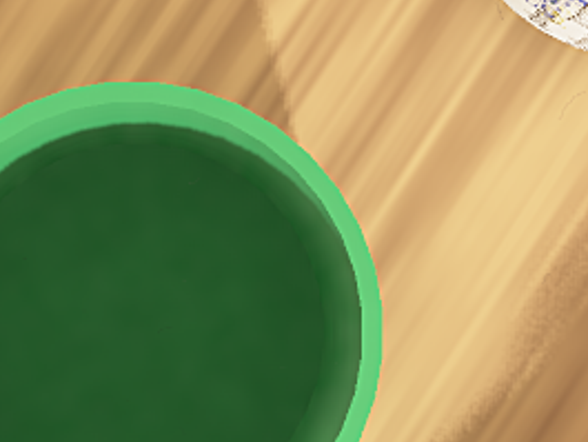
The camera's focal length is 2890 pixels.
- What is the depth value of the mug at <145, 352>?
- around 0.511 m
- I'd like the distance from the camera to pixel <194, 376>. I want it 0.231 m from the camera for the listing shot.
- around 0.511 m
